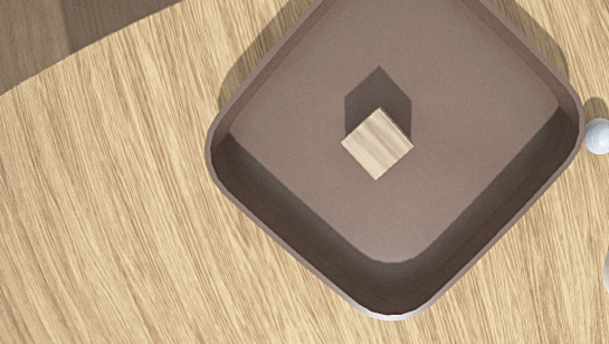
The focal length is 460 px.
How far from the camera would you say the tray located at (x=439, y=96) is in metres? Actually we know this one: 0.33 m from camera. 0.33 m
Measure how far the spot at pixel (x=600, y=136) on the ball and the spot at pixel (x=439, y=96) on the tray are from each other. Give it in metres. about 0.129 m
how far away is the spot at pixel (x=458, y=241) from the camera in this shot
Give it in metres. about 0.348 m
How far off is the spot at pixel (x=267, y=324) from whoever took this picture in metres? about 0.396 m
